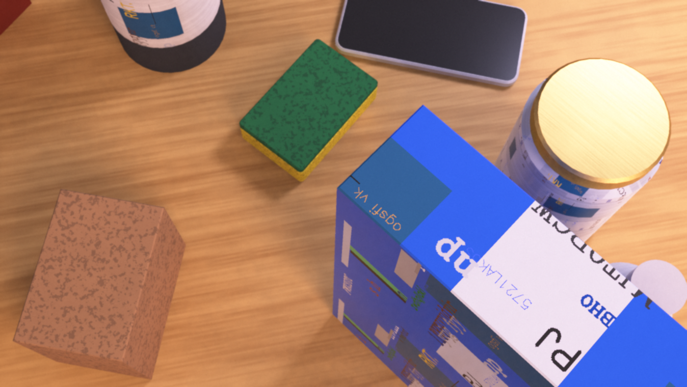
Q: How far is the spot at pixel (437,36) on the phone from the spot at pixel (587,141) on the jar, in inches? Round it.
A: 9
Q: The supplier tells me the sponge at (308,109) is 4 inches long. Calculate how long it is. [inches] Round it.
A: 4
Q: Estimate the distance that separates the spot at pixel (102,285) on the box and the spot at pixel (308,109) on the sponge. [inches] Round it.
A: 8
